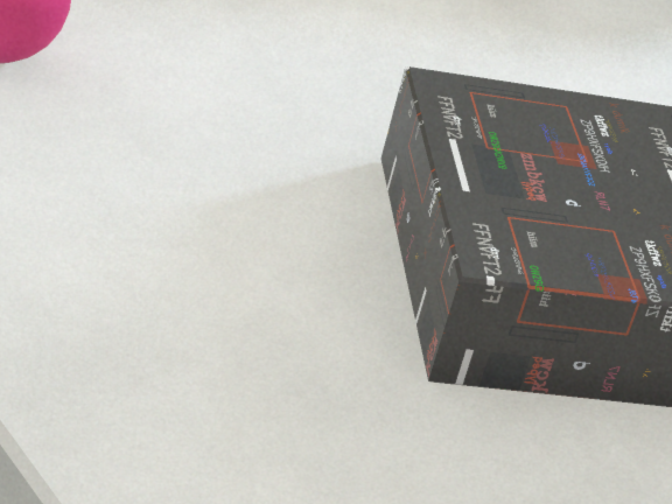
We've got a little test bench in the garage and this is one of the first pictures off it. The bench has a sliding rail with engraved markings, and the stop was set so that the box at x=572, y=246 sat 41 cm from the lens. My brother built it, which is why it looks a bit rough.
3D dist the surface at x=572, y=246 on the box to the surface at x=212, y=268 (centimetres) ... 8
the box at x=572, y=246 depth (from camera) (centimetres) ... 41
